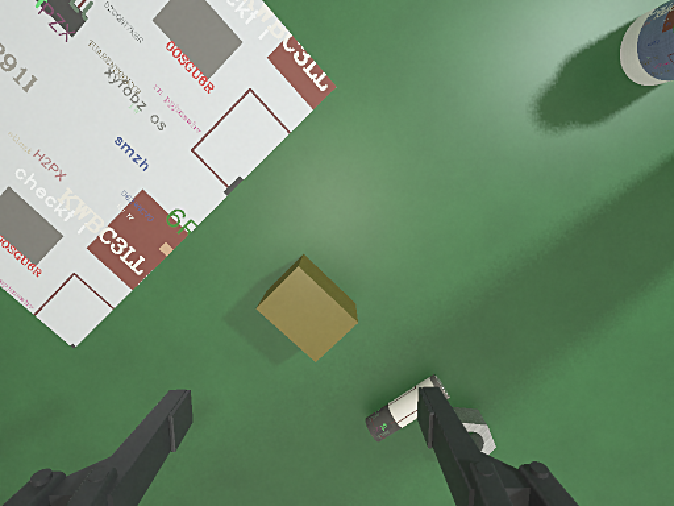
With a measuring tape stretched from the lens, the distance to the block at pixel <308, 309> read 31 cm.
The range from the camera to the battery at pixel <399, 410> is 35.9 cm.
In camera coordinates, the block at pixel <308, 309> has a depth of 31 cm.
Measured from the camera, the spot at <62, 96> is 31.7 cm away.
